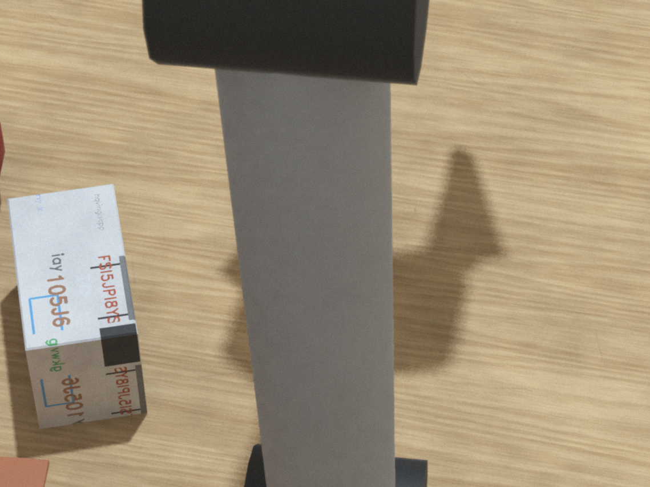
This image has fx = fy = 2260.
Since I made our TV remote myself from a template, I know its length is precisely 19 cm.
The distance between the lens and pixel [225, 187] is 115 cm.
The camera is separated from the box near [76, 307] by 102 cm.
